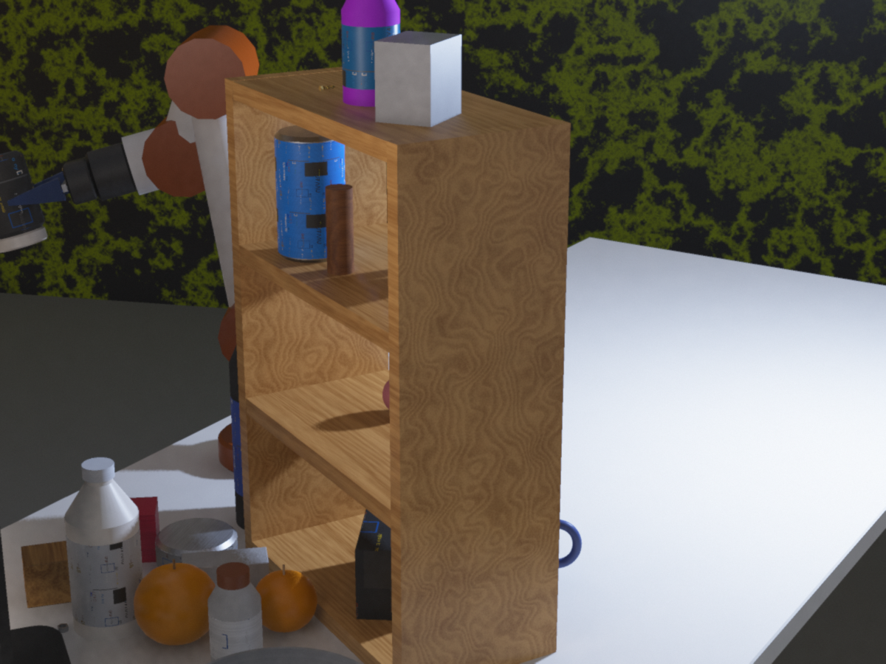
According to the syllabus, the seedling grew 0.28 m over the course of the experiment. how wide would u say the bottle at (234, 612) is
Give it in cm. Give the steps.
Distance from the camera: about 146.0 cm
Endpoints: (208, 612), (260, 610)
Size in the image = sqrt((260 - 208)^2 + (612 - 610)^2) = 52 px
Focal length: about 1610 px
Physical size = distance from the camera * size in the image / focal length = 146.0 * 52 / 1610 = 4.7 cm
